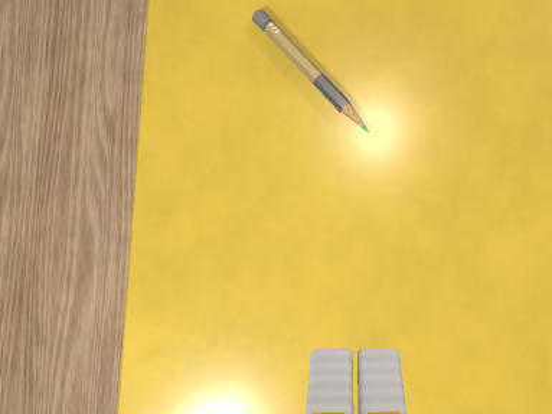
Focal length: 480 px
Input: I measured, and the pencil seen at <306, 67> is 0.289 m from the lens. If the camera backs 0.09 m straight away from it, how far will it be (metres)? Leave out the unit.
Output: 0.379
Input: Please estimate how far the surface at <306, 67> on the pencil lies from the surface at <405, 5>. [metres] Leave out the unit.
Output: 0.072
